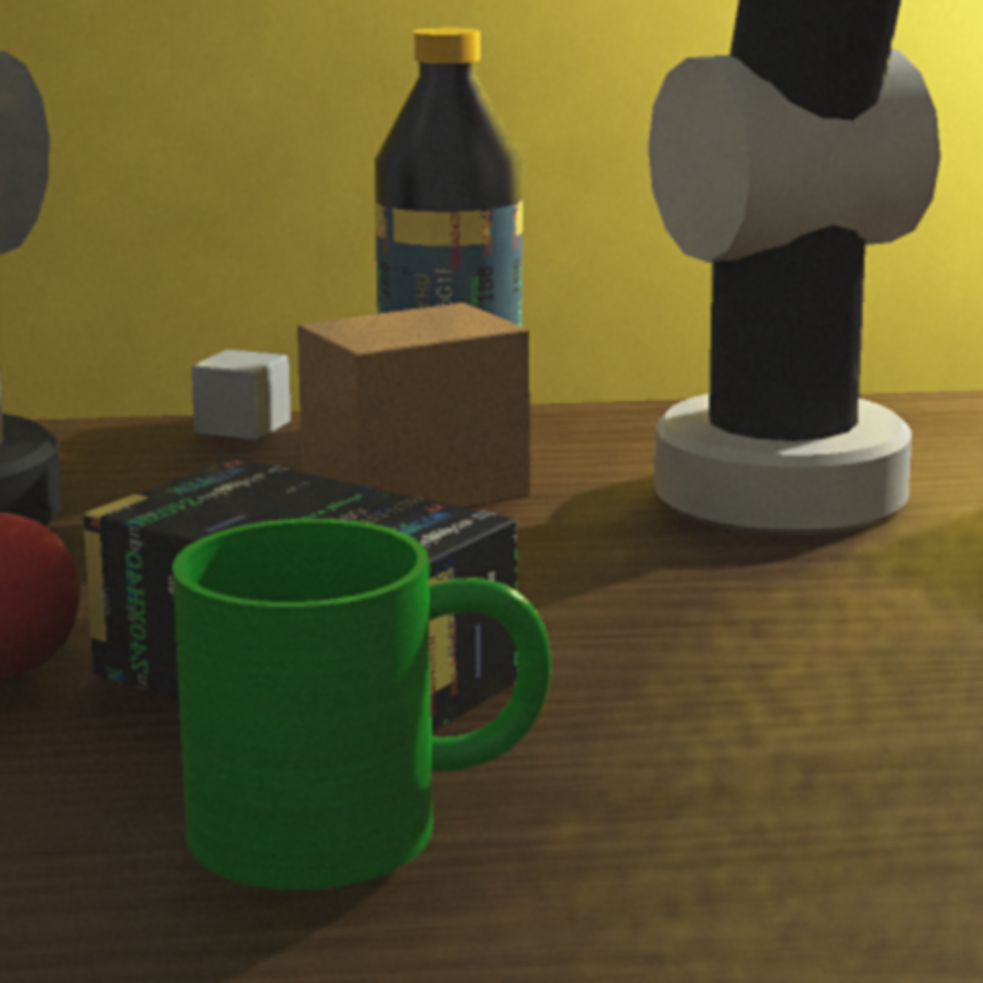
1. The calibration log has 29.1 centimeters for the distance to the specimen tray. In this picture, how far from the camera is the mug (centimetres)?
56.8
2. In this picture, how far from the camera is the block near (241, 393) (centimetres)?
99.5
